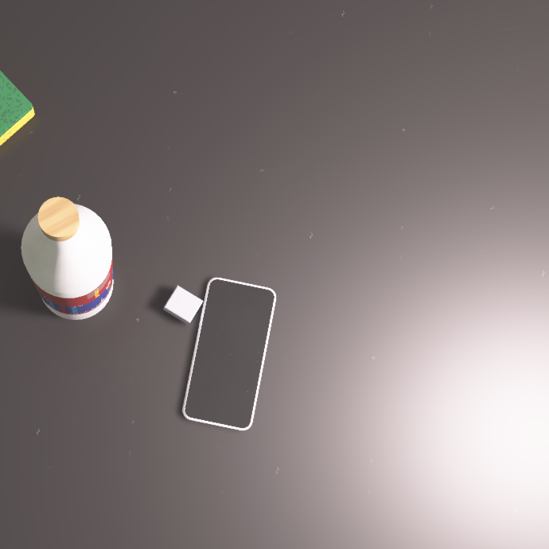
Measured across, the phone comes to 0.069 meters.
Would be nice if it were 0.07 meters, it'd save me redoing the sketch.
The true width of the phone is 0.069 meters.
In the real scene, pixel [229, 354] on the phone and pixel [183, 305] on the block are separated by 0.068 meters, point to point.
